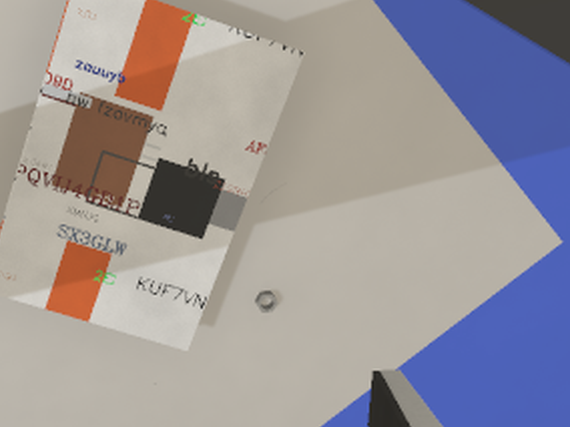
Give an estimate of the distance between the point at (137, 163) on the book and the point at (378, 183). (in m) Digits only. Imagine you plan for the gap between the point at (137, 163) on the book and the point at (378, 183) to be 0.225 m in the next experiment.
0.163
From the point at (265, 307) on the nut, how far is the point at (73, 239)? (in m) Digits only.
0.143
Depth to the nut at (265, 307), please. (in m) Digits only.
0.503
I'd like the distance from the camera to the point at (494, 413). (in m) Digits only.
0.569
